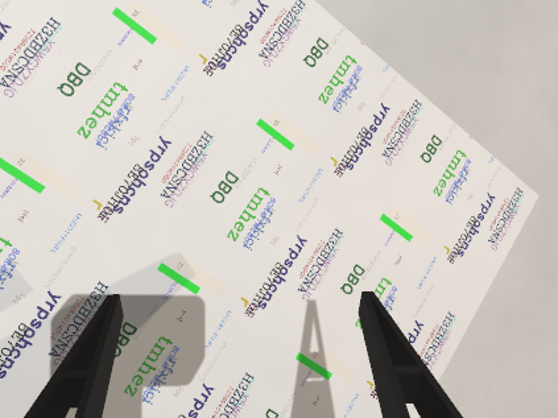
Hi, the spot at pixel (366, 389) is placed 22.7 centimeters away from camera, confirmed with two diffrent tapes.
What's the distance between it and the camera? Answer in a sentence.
The depth is 22.7 centimeters.

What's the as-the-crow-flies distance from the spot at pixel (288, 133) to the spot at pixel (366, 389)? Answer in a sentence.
It comes to 11.7 centimeters.

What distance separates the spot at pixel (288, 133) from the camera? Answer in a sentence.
That's 20.8 centimeters.

